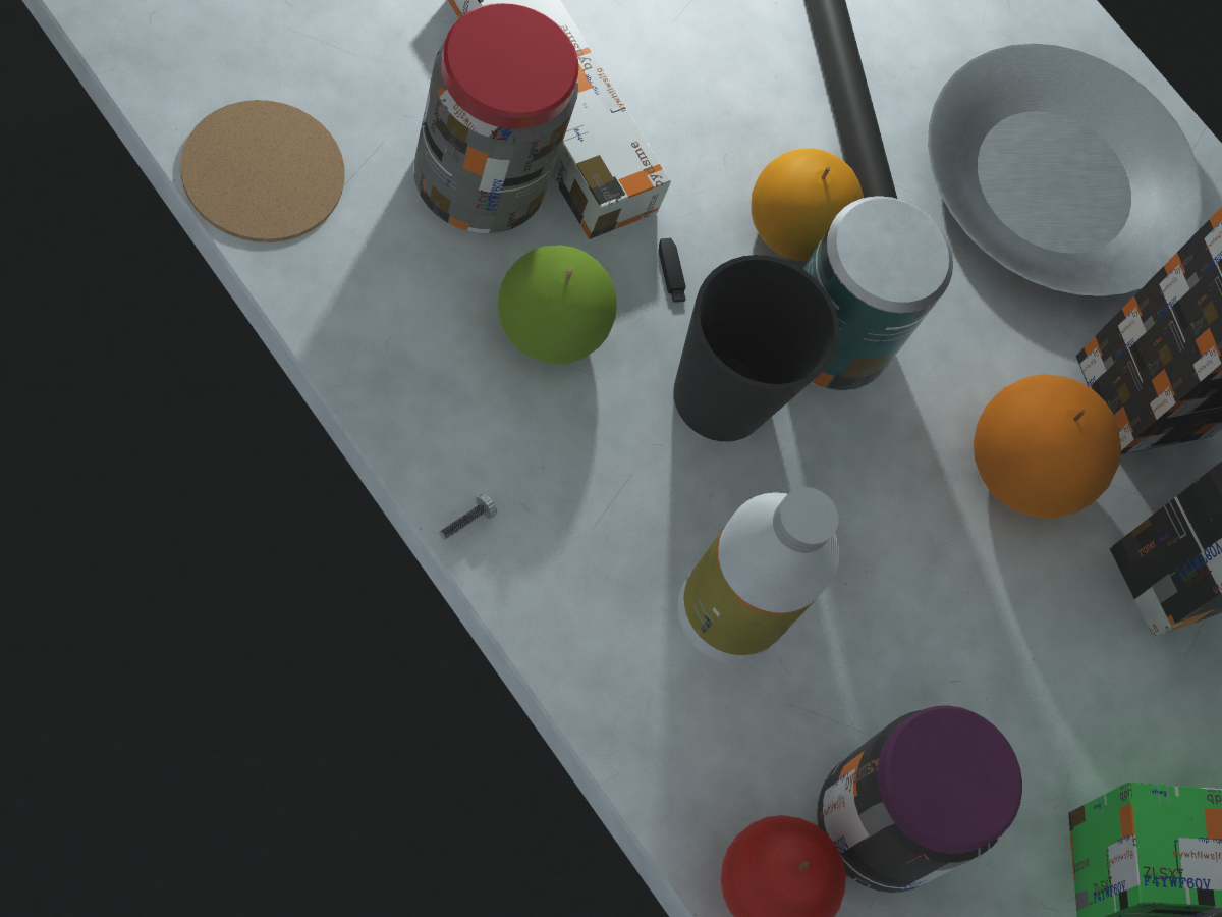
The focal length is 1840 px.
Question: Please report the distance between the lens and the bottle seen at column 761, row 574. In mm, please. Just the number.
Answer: 928

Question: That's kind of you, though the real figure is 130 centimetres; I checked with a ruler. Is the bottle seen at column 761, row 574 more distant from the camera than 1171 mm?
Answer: Yes.

